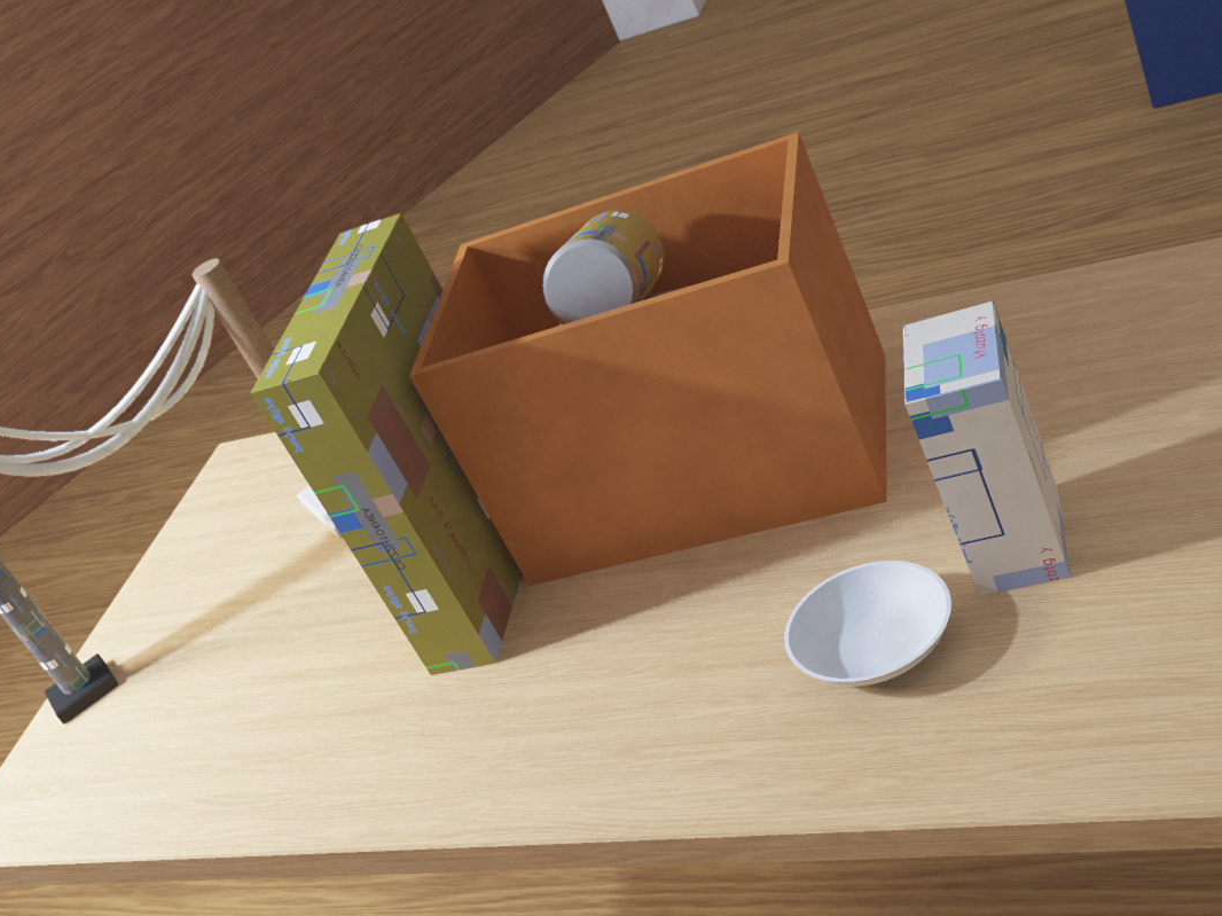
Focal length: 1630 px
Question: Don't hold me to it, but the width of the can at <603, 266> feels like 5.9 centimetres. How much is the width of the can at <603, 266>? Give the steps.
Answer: Depth ≈ 123.0 cm
Edge pixels: (588, 221), (615, 308)
Span in the image = √((615 − 588)² + (308 − 221)²) = 91 px
True span = depth × span in the image / focal length = 123.0 × 91 / 1630 = 6.9 cm
